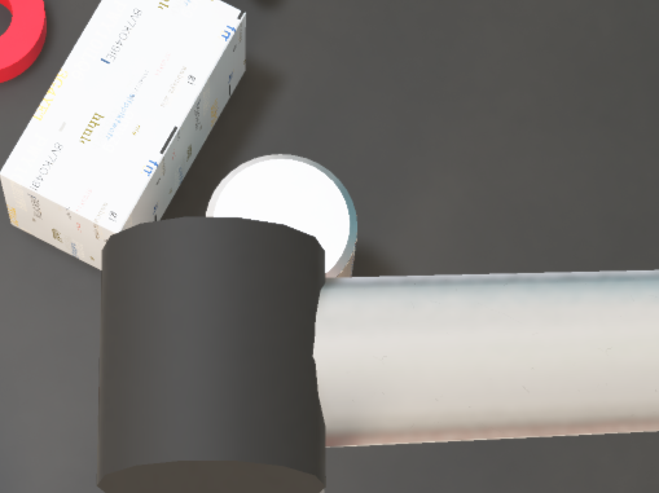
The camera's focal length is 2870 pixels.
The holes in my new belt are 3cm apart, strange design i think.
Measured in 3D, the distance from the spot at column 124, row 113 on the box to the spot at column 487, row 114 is 21cm.
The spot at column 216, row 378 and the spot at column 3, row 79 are 75cm apart.
